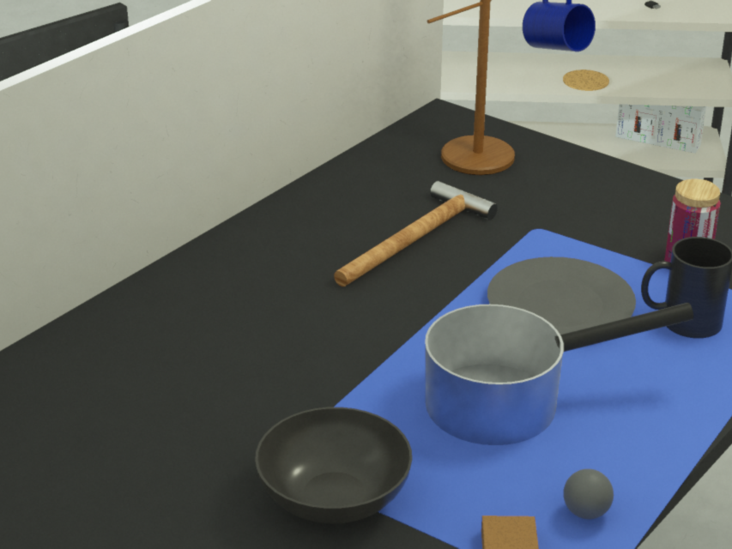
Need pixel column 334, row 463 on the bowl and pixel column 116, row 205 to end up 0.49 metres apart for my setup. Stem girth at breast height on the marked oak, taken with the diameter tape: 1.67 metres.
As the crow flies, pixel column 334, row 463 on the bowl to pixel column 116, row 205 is 0.53 metres.
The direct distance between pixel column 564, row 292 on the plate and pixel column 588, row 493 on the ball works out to 0.48 metres.
